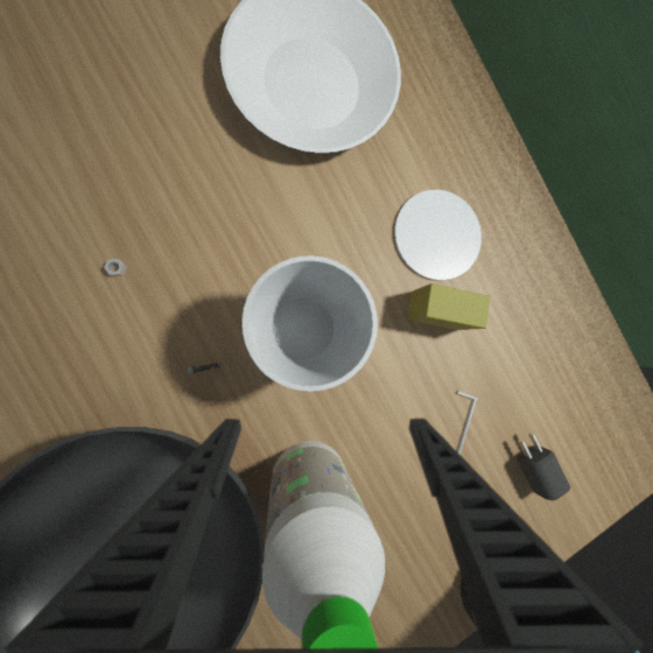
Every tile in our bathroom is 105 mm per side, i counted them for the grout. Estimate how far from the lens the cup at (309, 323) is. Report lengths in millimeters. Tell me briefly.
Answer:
Looks like 273 mm.
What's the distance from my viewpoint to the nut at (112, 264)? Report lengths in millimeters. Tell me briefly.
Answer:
Its depth is about 253 mm.
